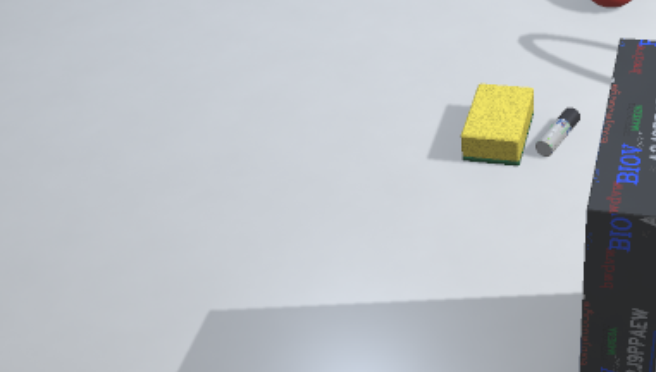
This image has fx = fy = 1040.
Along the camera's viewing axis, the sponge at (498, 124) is 113 cm out.
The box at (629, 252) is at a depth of 66.2 cm.
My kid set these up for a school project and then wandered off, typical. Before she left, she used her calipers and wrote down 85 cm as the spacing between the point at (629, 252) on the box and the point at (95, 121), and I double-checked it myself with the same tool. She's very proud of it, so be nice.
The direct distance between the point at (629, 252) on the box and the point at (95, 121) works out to 85 cm.
